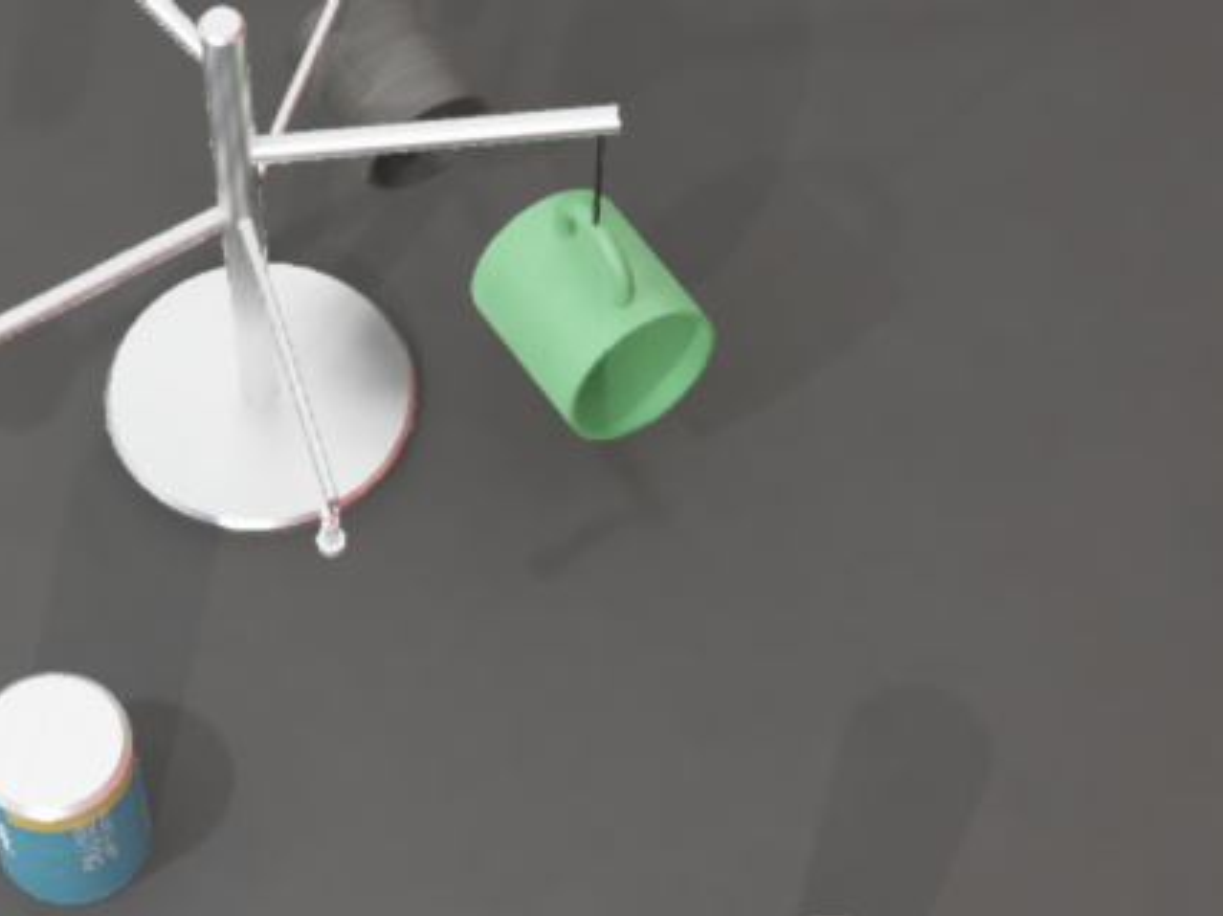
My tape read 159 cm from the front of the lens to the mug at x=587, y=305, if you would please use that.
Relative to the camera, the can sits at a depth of 151 cm.
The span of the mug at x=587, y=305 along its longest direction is 12 cm.
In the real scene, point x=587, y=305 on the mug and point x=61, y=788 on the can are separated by 34 cm, point to point.
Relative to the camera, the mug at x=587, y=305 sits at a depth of 159 cm.
